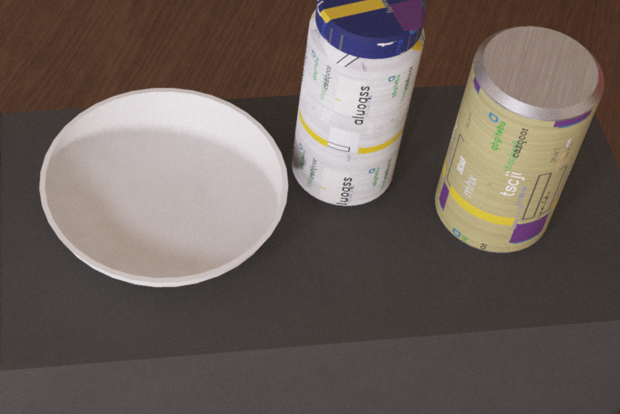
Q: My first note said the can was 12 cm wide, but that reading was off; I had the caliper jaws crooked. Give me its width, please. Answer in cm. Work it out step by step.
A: Distance: about 61.7 cm
Edge pixels: (458, 115), (573, 163)
Span in pixels = sqrt((573 - 458)^2 + (163 - 115)^2) = 125 px
Focal length: about 1170 px
Real span = distance * span in pixels / focal length = 61.7 * 125 / 1170 = 6.6 cm
